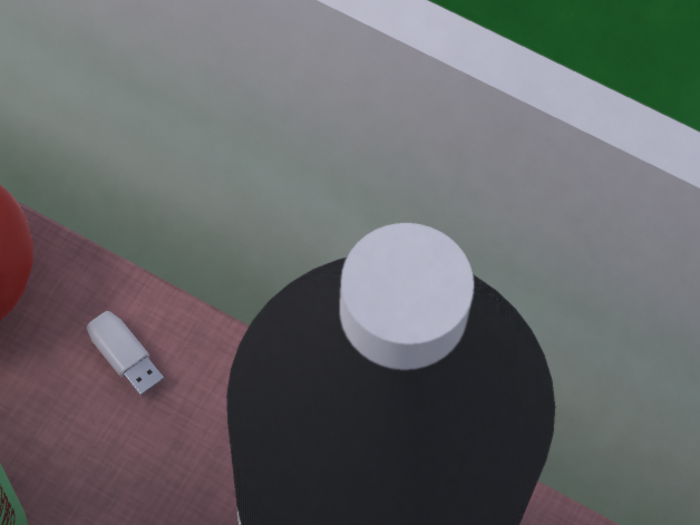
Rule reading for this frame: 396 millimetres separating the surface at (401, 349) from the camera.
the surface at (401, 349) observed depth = 396 millimetres
